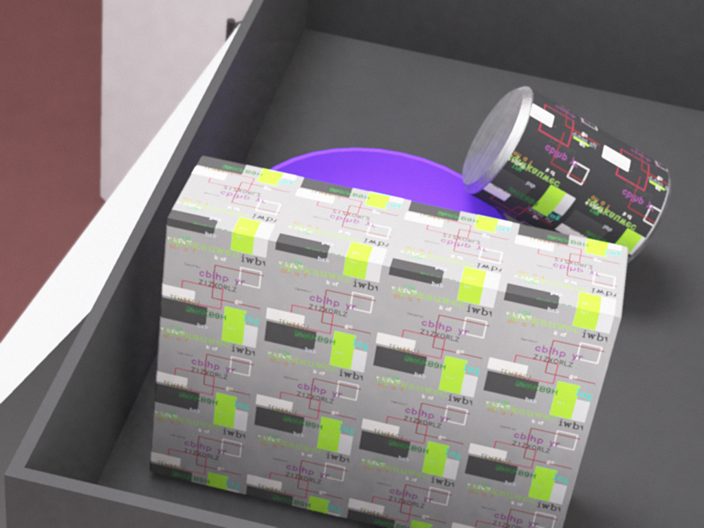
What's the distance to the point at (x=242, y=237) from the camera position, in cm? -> 76.2
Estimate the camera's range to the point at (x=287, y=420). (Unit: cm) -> 81.9
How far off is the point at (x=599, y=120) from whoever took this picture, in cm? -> 117.4
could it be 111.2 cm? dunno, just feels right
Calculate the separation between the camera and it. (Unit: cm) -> 117.4
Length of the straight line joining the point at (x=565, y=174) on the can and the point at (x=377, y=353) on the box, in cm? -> 22.5
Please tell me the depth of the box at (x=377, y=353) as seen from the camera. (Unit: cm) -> 78.4
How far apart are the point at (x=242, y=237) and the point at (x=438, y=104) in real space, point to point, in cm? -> 43.4
